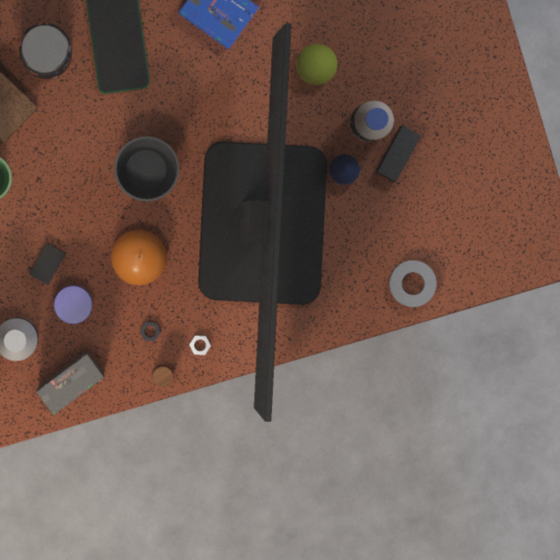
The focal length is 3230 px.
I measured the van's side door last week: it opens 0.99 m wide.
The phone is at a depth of 4.46 m.
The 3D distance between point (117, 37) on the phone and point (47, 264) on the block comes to 0.33 m.
